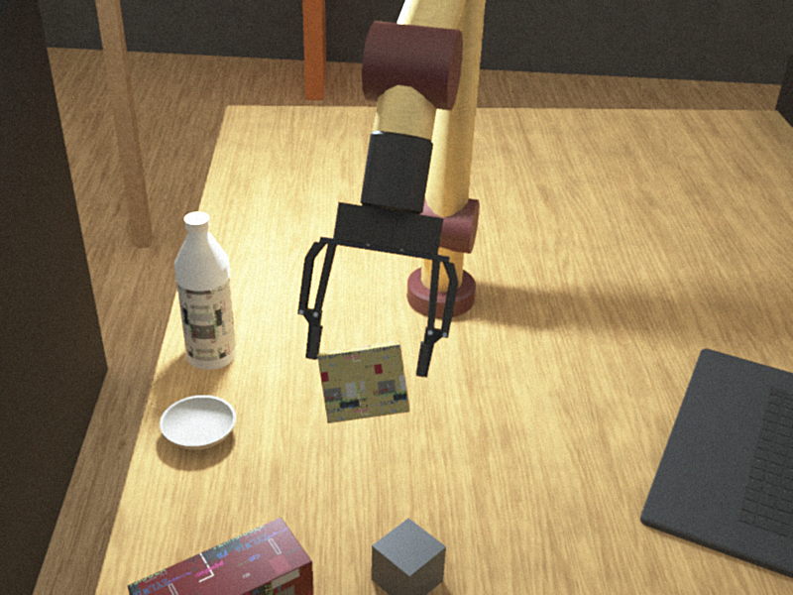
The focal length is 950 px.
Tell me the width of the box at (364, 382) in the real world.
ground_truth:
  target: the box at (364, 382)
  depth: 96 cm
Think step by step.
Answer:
Depth = 96.0 cm (as stated)
Edge pixels: (322, 388), (405, 376)
Apparent size = sqrt((405 - 322)^2 + (388 - 376)^2) = 84 px
Real size = depth * apparent size / focal length = 96.0 * 84 / 950 = 8.5 cm
